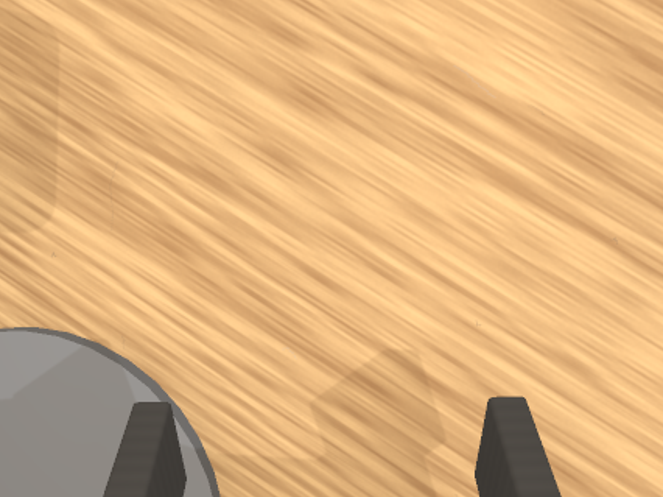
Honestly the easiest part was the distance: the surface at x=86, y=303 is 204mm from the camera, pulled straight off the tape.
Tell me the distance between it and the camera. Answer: 204mm.
